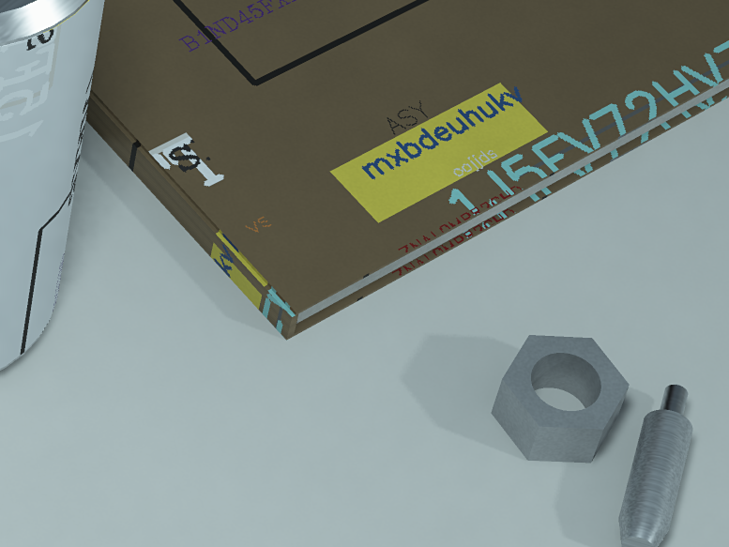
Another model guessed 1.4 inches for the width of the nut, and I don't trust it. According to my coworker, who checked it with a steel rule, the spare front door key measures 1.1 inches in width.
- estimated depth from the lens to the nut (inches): 32.3
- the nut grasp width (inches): 1
